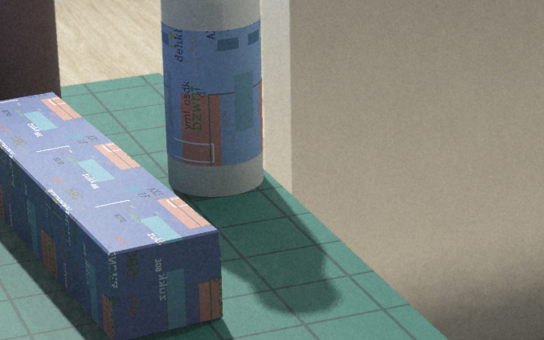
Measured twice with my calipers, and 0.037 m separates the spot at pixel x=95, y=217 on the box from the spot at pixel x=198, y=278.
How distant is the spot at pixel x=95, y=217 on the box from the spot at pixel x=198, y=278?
According to the information above, 0.037 m.
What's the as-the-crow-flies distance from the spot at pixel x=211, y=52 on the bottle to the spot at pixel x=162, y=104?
Straight line: 0.115 m.
